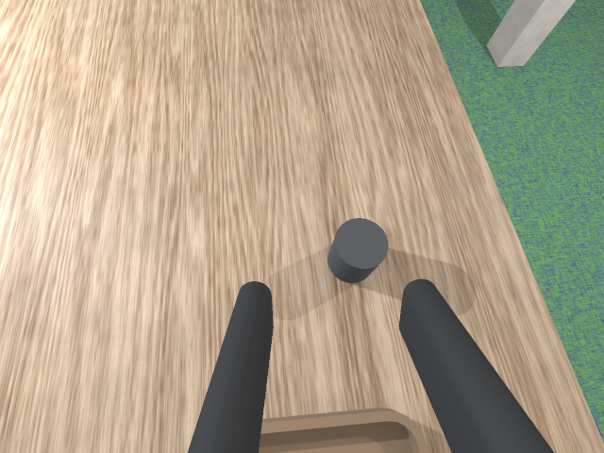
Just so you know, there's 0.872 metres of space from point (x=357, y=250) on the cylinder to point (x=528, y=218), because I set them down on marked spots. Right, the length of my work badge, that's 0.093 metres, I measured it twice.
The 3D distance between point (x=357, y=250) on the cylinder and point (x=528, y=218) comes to 0.872 metres.
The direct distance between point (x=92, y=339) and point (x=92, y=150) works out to 0.125 metres.
